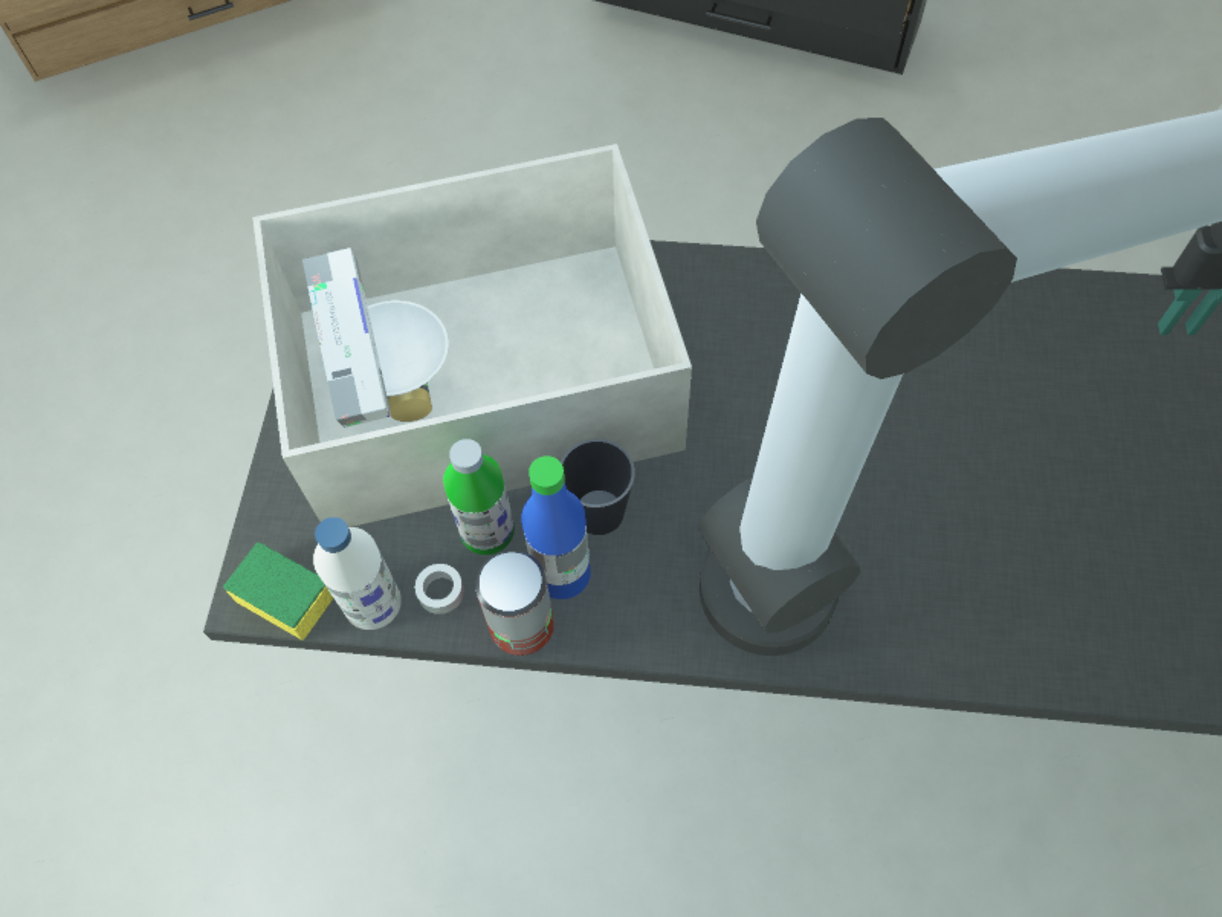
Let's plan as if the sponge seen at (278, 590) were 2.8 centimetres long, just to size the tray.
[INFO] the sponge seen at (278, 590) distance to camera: 113.7 centimetres
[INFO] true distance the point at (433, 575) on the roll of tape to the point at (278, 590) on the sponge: 15.5 centimetres
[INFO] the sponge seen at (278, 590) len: 9.7 centimetres
